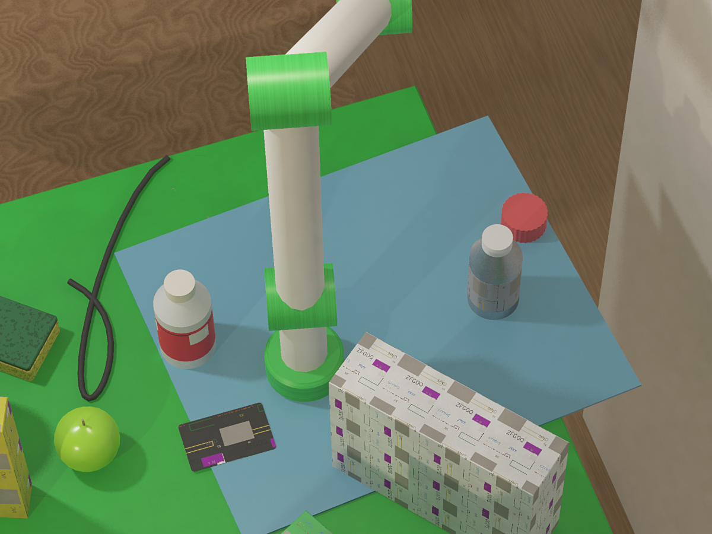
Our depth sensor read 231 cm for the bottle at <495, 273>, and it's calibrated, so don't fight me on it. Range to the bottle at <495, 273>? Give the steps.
Distance = 231.0 cm (from the question)
So the depth is 231.0 cm.
